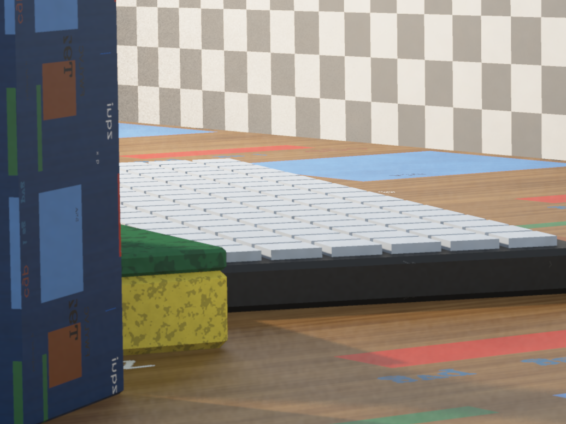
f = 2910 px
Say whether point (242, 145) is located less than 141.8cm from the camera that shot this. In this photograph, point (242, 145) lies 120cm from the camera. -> yep
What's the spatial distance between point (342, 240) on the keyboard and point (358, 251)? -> 1.5cm
